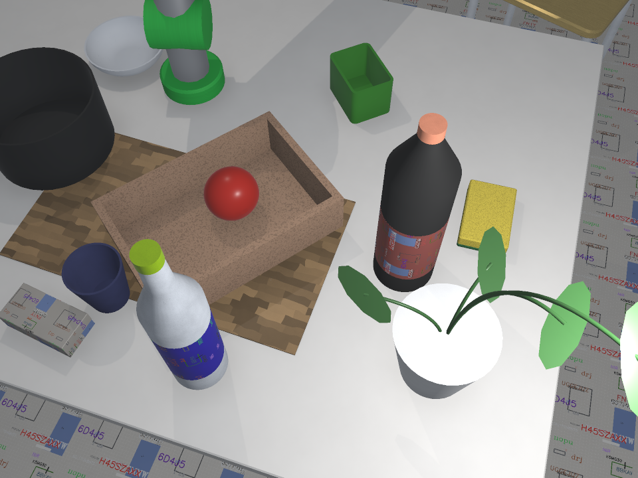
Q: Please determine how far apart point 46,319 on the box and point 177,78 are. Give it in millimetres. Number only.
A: 461
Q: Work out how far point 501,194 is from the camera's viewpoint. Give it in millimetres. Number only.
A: 962
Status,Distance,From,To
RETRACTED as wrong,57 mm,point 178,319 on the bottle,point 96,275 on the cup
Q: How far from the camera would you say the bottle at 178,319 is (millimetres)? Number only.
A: 669
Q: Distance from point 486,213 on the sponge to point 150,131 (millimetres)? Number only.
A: 566
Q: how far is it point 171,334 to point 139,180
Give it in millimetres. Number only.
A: 322
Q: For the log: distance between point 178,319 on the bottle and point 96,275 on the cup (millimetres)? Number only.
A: 288
